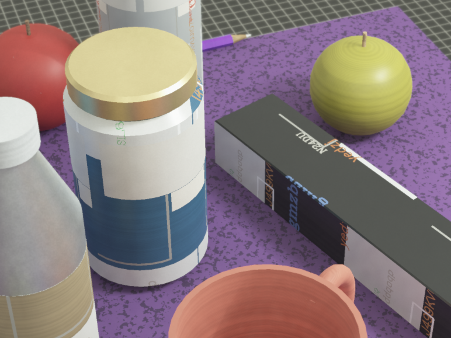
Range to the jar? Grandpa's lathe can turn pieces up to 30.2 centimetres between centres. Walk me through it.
Actual span: about 7.0 cm
Edge pixels: (70, 158), (205, 154)
Span in the image = sqrt((205 - 70)^2 + (158 - 154)^2) = 135 px
Focal length: about 1050 px
Distance = focal length * actual span / span in the image = 1050 * 7.0 / 135 = 54.4 cm
